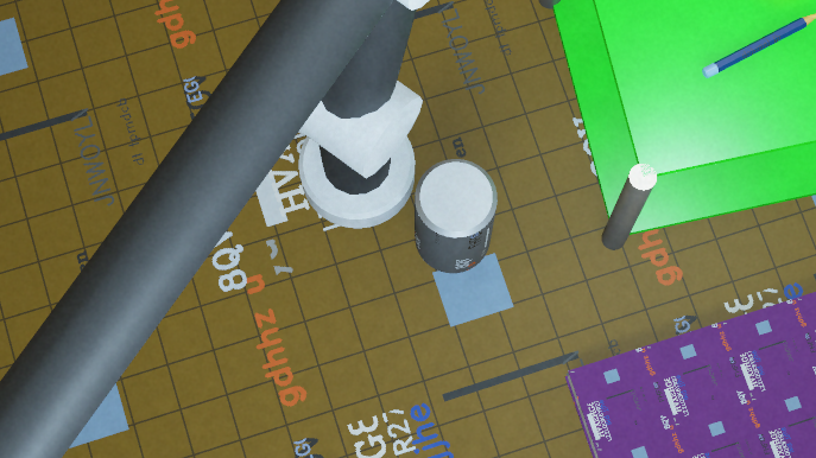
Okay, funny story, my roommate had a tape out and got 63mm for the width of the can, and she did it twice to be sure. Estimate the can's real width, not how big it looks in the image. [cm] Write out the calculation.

True size ≈ 6.3 cm (as stated)
No estimate is needed, so the answer is 6.3 cm.
